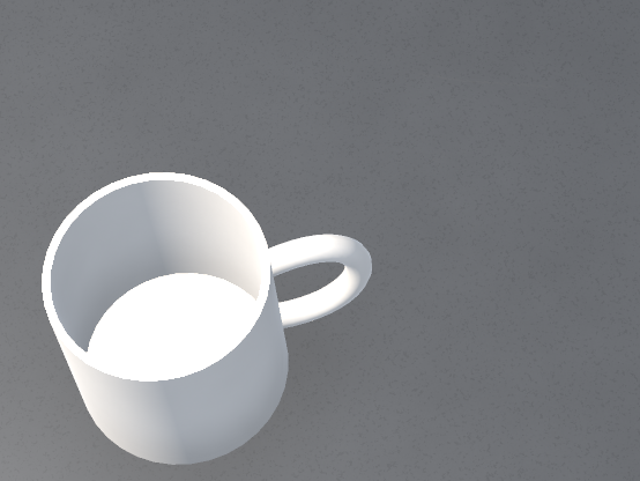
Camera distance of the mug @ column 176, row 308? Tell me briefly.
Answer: Depth: 32.9 inches.
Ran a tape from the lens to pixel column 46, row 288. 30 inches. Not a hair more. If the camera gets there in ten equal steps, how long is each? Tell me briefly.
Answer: Going by the figure you gave, it's 3 inches.
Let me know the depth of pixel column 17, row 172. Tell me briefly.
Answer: It's 34.6 inches away.
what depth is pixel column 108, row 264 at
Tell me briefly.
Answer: The depth is 32.2 inches.
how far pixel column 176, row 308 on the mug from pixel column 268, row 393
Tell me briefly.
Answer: It comes to 2.3 inches.
